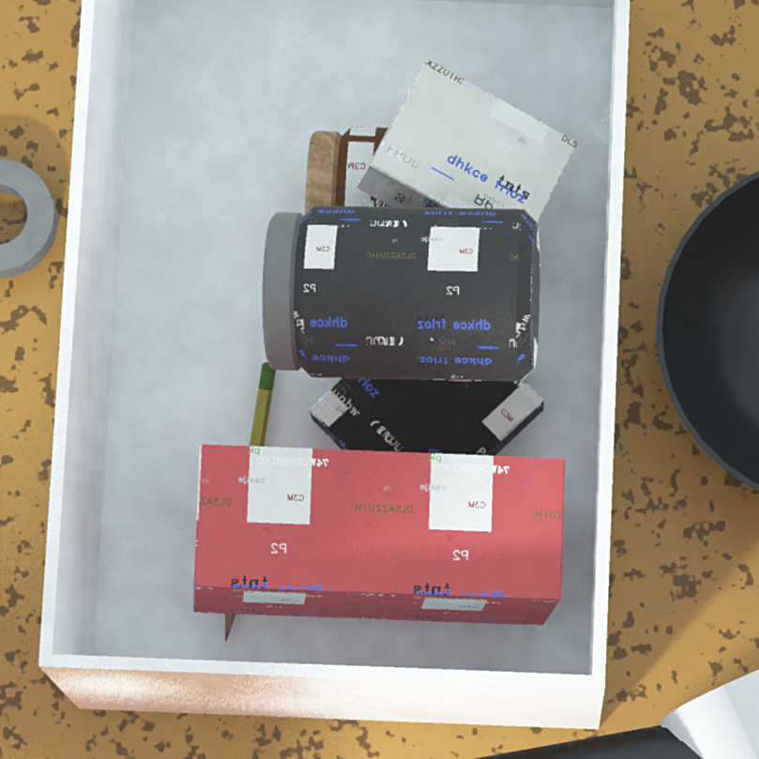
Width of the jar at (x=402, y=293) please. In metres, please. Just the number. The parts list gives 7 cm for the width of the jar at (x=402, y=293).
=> 0.07
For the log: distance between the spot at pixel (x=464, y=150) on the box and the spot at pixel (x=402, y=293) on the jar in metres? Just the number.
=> 0.1
